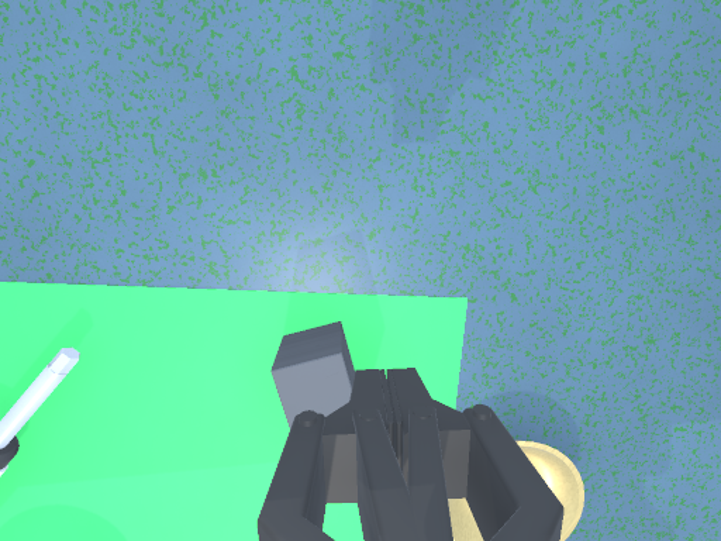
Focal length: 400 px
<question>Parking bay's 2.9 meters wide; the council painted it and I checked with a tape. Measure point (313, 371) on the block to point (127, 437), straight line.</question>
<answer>Around 0.125 meters</answer>
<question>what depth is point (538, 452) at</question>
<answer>Around 0.224 meters</answer>
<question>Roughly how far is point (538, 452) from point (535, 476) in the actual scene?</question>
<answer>Around 0.167 meters</answer>
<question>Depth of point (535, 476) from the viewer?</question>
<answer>Around 0.082 meters</answer>
